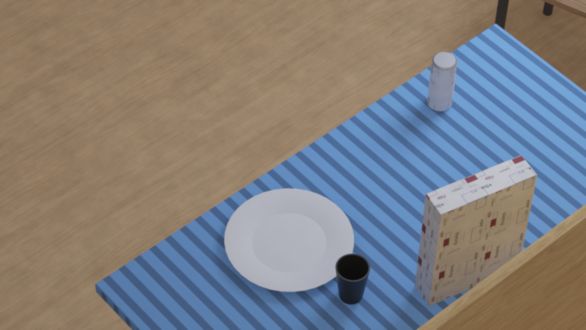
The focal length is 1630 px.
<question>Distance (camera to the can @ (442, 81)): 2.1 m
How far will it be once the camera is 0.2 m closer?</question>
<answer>1.9 m.</answer>
